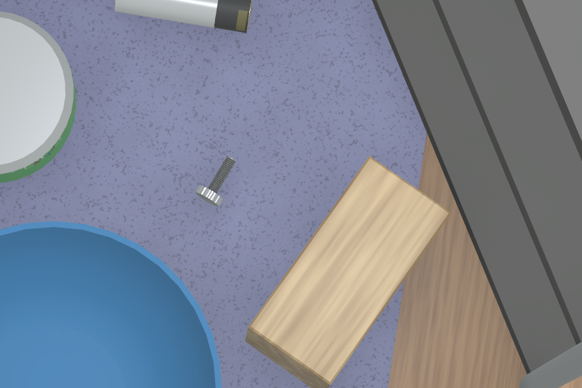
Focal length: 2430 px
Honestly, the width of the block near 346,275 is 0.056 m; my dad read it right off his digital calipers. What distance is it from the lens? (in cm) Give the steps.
True span: about 5.6 cm, as given
Edges: (305, 246), (386, 304)
Apparent span = sqrt((386 - 305)^2 + (304 - 246)^2) = 100 px
Depth = focal length * true span / apparent span = 2430 * 5.6 / 100 = 136.1 cm
